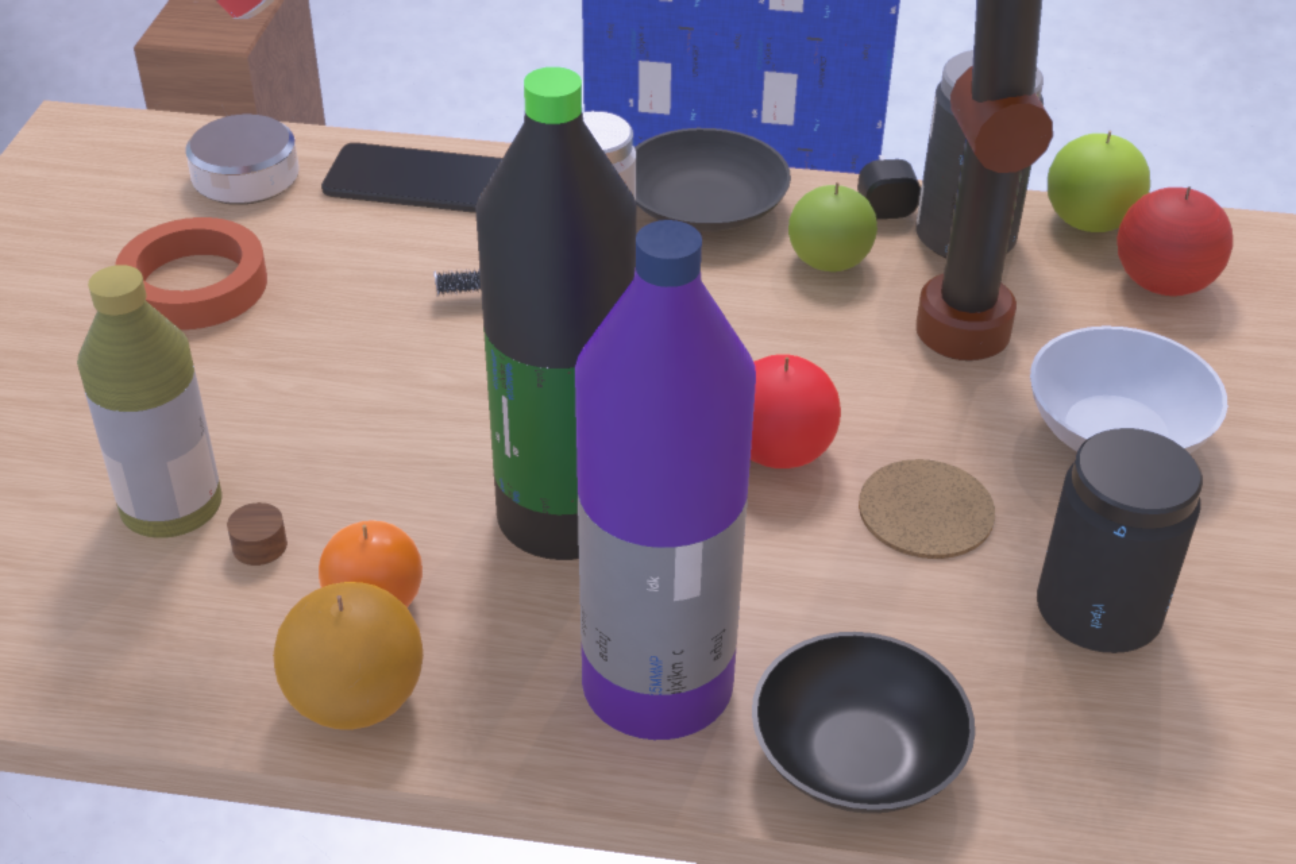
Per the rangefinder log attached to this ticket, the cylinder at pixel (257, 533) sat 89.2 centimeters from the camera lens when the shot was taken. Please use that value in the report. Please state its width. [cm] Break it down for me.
Depth ≈ 89.2 cm (your figure)
Edge pixels: (229, 539), (283, 528)
Size in pixels = √((283 − 229)² + (539 − 528)²) = 55 px
Focal length ≈ 1680 px
Real size = depth × size in pixels / focal length = 89.2 × 55 / 1680 = 2.9 cm
